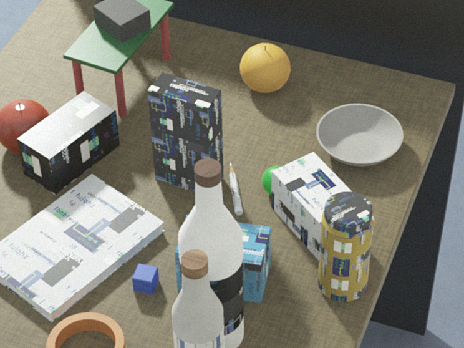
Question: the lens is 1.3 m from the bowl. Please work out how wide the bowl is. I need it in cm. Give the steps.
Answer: Depth = 130.0 cm (your figure)
Edge pixels: (317, 134), (402, 134)
Apparent span = 402 − 317 = 85 px
Focal length ≈ 1200 px
True span = depth × apparent span / focal length = 130.0 × 85 / 1200 = 9.2 cm
